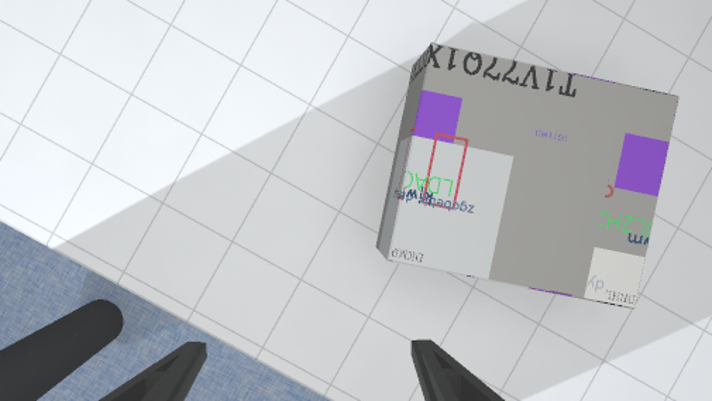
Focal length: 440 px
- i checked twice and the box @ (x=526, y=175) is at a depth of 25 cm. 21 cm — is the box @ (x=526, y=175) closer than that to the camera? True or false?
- false
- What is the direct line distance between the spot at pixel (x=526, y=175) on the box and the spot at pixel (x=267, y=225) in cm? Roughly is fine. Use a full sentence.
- Measured in 3D, the distance from the spot at pixel (x=526, y=175) on the box to the spot at pixel (x=267, y=225) is 16 cm.
